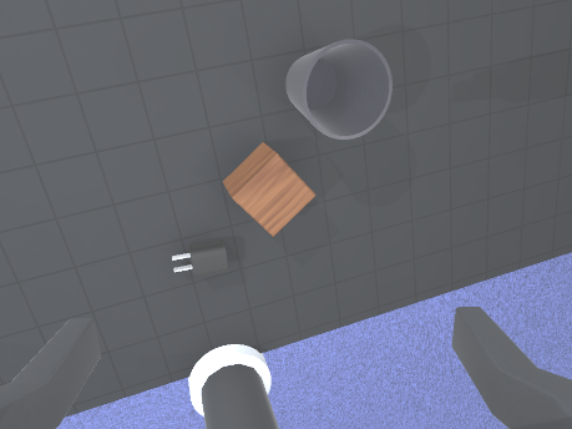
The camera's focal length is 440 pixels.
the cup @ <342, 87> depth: 0.413 m
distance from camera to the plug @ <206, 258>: 0.416 m
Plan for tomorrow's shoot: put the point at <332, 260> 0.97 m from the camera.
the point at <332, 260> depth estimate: 0.49 m
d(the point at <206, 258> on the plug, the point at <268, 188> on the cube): 0.094 m
